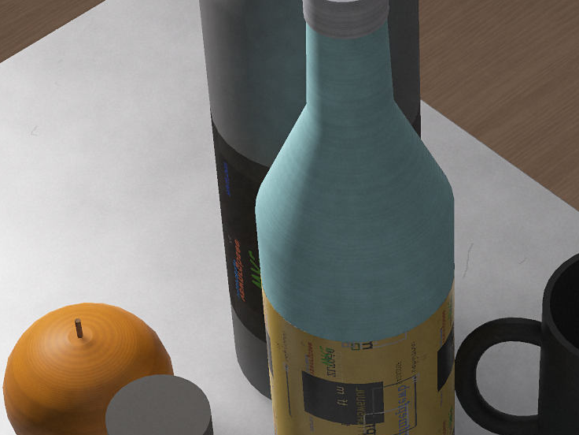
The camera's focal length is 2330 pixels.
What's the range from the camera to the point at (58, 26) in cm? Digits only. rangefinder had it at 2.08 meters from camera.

208

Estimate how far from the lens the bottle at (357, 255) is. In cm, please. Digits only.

77.3

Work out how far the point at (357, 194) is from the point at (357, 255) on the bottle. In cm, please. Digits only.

2.2

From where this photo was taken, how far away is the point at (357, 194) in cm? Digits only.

76.4

